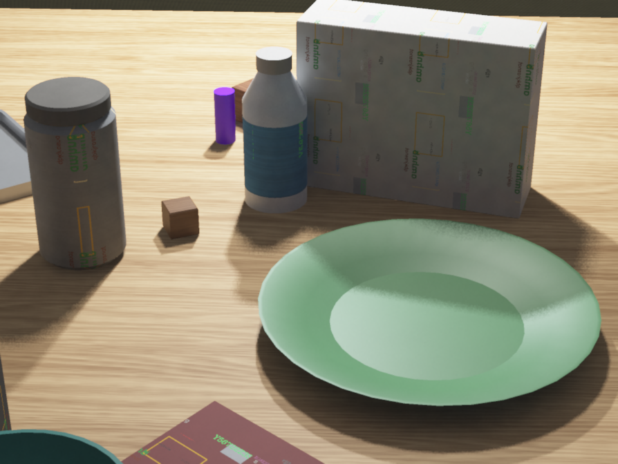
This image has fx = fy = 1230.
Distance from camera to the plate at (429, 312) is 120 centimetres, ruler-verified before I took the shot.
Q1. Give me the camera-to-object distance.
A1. 120 centimetres.

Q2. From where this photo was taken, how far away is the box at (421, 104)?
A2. 134.5 centimetres.

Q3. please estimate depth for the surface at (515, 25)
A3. 133.3 centimetres.

